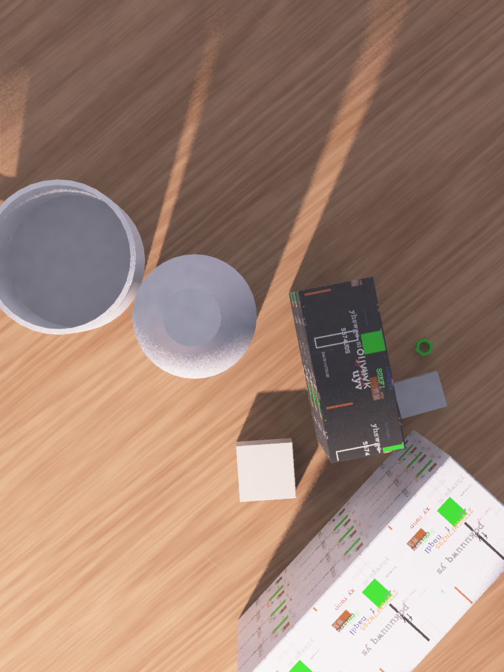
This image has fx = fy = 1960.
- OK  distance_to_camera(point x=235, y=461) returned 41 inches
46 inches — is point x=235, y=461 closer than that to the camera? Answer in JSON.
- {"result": true}
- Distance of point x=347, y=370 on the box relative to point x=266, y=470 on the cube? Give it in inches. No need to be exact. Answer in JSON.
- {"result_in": 6}
